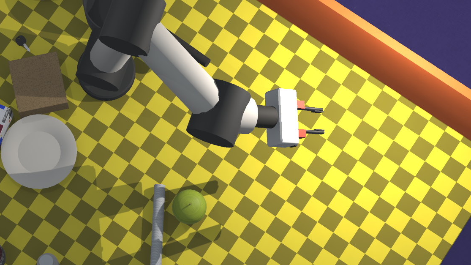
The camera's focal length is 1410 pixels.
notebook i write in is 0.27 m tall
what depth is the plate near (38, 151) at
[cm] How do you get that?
Real size: about 17.0 cm
Endpoints: (1, 151), (76, 151)
Size in pixels = 76 - 1 = 75 px
Depth = focal length * real size / size in pixels = 1410 * 17.0 / 75 = 319.6 cm
